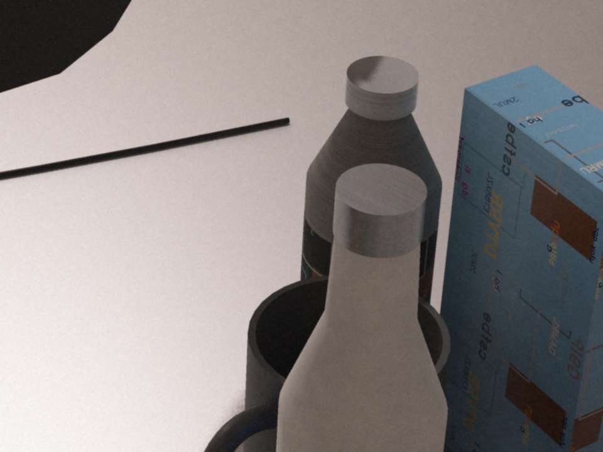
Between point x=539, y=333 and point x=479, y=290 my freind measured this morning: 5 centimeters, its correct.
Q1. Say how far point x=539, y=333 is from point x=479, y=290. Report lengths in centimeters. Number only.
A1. 5

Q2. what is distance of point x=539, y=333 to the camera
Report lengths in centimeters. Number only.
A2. 102.1

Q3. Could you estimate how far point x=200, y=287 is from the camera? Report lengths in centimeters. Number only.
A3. 124.8

